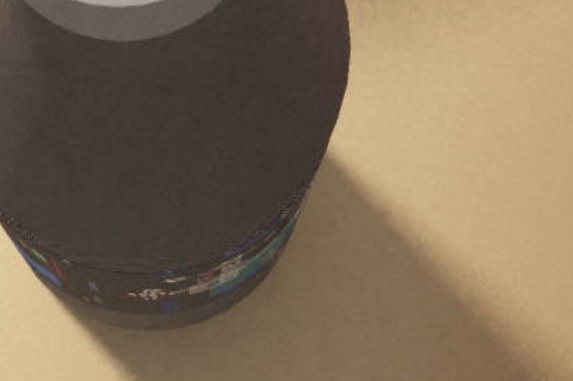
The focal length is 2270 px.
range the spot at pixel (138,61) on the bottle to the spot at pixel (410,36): 0.212 metres
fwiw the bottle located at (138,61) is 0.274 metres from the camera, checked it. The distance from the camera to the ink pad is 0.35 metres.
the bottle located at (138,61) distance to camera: 0.274 metres
